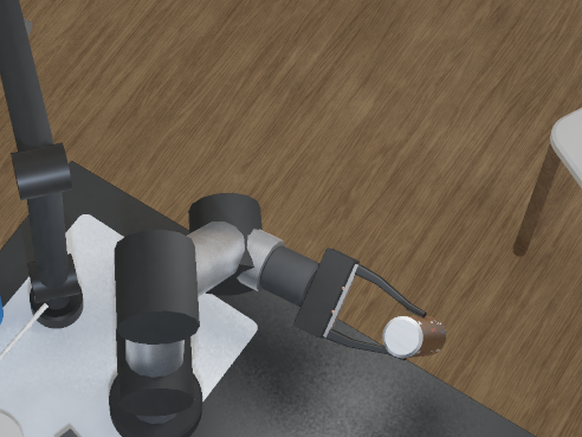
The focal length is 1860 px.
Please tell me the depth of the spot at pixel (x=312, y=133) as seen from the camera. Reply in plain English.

The camera is separated from the spot at pixel (x=312, y=133) by 3.79 meters.

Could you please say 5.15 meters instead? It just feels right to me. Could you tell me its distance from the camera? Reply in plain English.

In camera coordinates, the spot at pixel (x=312, y=133) has a depth of 3.79 meters.

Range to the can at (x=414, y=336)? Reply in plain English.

The distance from the camera to the can at (x=414, y=336) is 2.37 meters.

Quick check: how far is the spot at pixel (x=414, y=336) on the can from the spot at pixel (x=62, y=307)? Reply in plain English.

Measured point to point, the spot at pixel (x=414, y=336) on the can and the spot at pixel (x=62, y=307) are 0.54 meters apart.

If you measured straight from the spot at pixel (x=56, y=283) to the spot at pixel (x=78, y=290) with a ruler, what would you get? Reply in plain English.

Measured in 3D, the distance from the spot at pixel (x=56, y=283) to the spot at pixel (x=78, y=290) is 0.04 meters.

